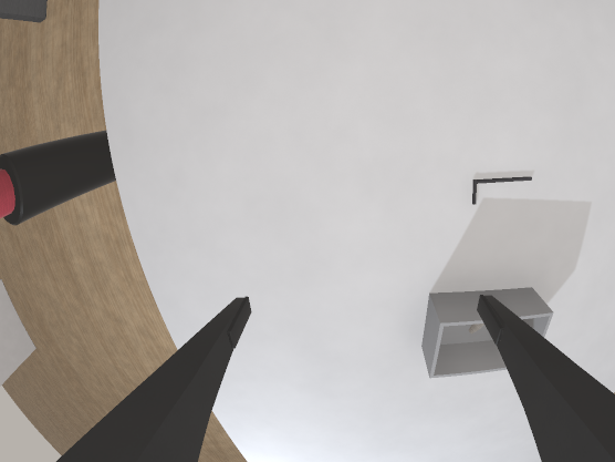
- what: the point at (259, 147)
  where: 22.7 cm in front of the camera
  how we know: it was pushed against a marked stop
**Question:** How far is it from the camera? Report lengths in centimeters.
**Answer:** 22.7 cm

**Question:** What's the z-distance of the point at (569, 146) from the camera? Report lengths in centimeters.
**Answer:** ~18.6 cm

